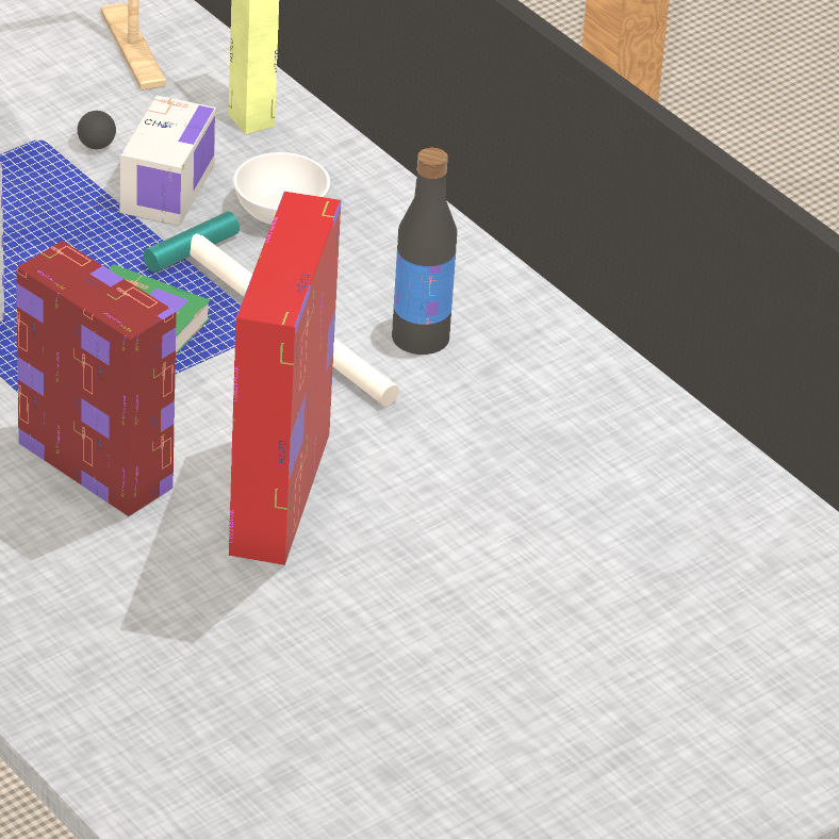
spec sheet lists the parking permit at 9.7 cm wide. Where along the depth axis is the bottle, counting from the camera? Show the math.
Actual size: about 5.8 cm
Endpoints: (398, 249), (455, 253)
Apparent size = sqrt((455 - 398)^2 + (253 - 249)^2) = 57 px
Focal length: about 4090 px
Distance = focal length * actual size / apparent size = 4090 * 5.8 / 57 = 416.2 cm
